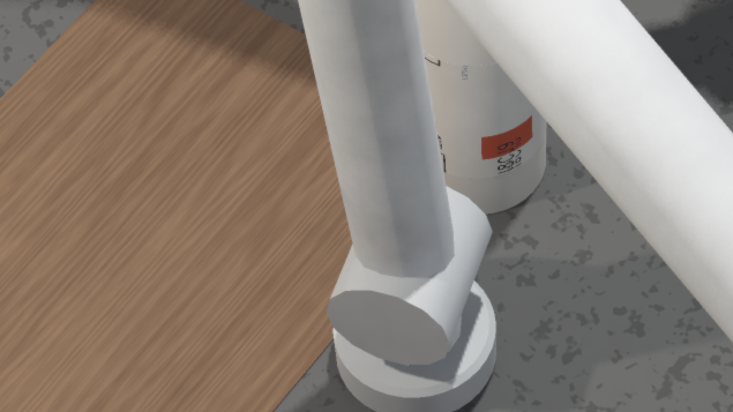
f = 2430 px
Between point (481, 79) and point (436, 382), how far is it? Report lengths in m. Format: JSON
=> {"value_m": 0.18}
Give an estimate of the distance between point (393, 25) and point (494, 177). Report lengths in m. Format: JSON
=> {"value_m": 0.33}
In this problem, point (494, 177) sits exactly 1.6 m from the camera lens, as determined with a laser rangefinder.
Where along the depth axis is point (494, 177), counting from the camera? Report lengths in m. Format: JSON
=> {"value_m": 1.6}
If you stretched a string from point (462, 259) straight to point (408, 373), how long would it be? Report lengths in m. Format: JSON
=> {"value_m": 0.09}
